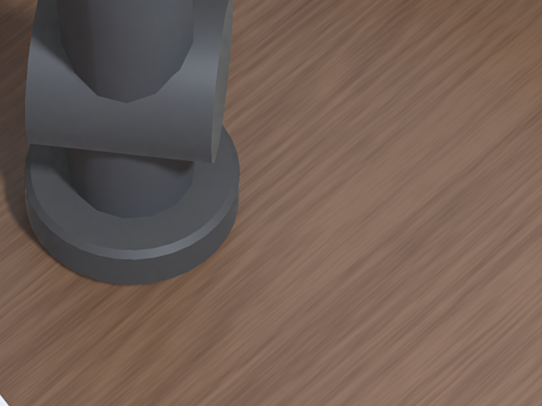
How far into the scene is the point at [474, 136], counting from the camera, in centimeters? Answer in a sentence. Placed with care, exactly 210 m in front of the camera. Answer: 210 m can't be right. It looks like about 214 centimeters.
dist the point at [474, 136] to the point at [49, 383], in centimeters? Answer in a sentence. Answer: I'd say 32 centimeters.
